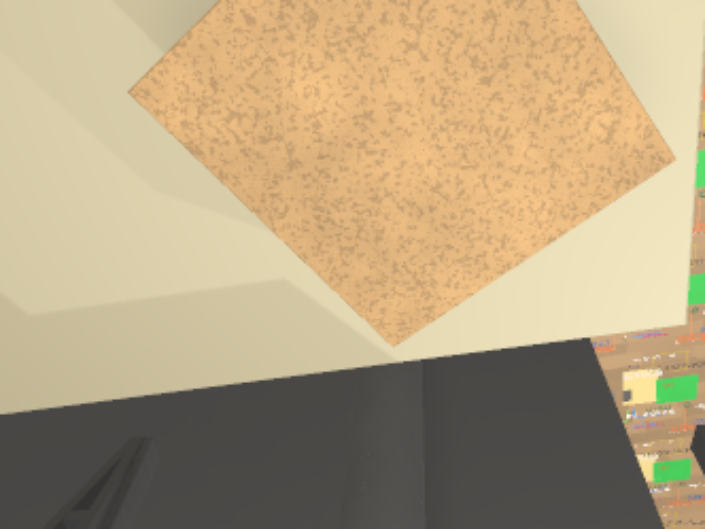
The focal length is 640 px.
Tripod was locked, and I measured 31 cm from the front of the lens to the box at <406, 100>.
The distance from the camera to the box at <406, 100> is 31 cm.
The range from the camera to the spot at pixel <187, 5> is 38 cm.
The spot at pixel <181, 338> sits 50.1 cm from the camera.
